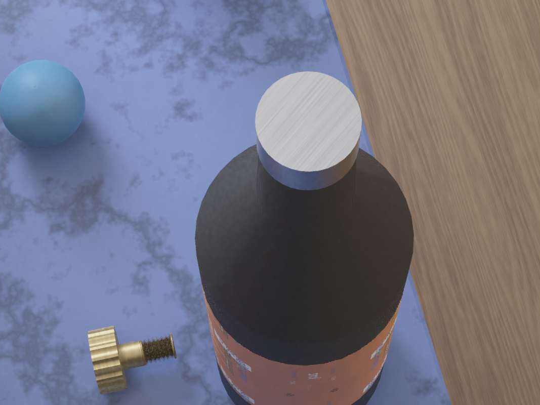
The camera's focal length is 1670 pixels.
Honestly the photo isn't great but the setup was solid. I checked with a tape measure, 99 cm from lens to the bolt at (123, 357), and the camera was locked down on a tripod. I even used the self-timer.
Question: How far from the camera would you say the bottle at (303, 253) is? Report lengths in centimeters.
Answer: It's 71.4 cm away.

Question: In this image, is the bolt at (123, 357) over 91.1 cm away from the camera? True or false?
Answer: true

